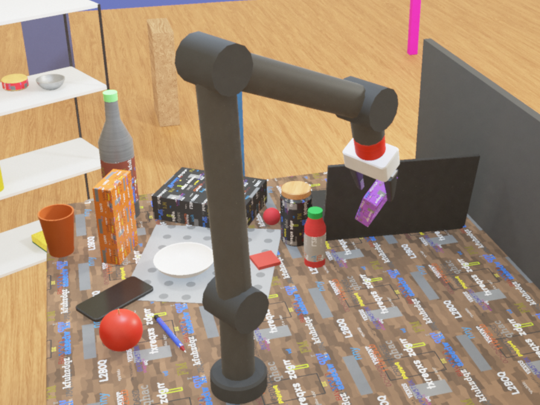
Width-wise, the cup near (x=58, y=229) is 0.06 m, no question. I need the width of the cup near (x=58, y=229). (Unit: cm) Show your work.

Physical size ≈ 6.0 cm (as stated)
There's nothing to calculate: the width is 6.0 cm.
